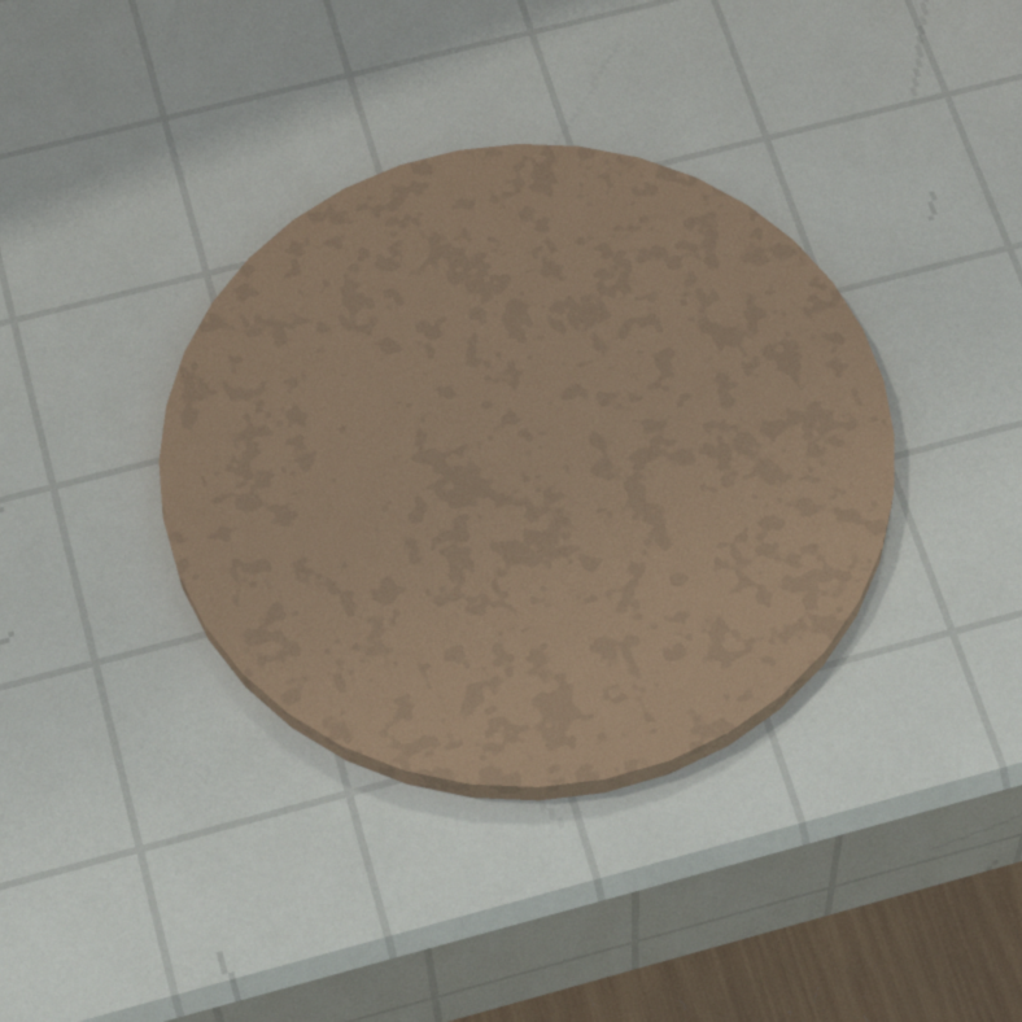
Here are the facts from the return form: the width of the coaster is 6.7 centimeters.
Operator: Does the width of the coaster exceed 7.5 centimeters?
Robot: no
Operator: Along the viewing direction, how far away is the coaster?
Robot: 29.8 centimeters
